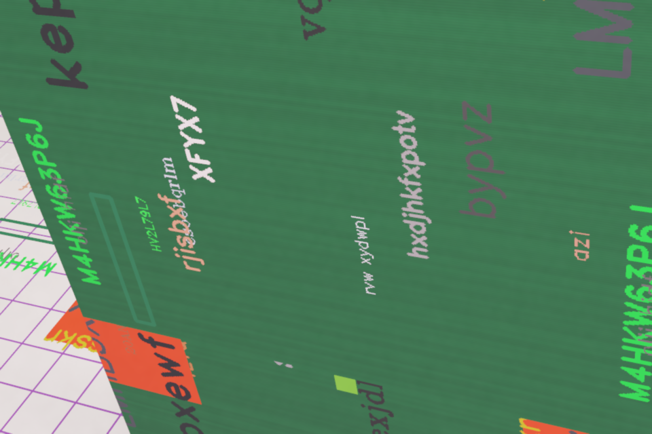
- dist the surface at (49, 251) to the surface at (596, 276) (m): 0.369
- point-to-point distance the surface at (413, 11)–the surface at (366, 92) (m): 0.027
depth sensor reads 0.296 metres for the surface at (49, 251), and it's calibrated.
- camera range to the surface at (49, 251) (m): 0.296
